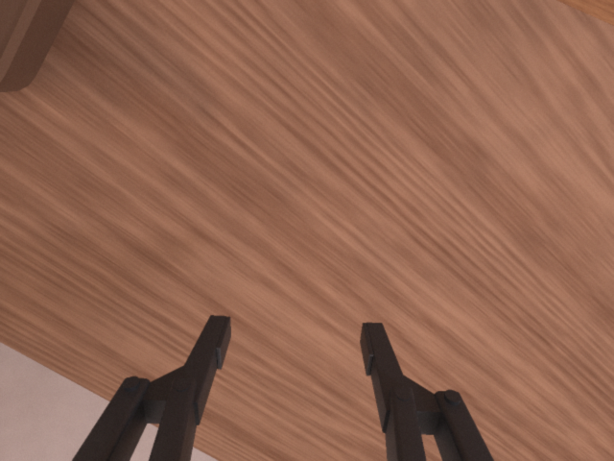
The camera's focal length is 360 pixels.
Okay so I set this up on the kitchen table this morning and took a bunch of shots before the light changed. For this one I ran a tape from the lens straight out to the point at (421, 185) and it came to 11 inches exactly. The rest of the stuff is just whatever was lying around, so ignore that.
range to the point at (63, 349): 13.4 inches
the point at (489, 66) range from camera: 9.7 inches
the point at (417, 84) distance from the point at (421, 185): 2.9 inches
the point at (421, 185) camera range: 11 inches
